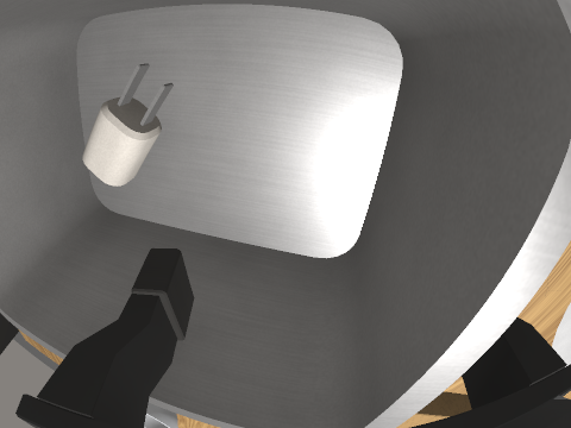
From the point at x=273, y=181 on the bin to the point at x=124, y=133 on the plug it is 59 millimetres.
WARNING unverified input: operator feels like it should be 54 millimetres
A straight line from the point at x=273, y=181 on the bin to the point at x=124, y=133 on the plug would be 59 millimetres long.
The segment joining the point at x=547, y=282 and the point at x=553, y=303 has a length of 28 millimetres.
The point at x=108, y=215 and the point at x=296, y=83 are 114 millimetres apart.
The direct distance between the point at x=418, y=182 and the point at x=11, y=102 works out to 137 millimetres.
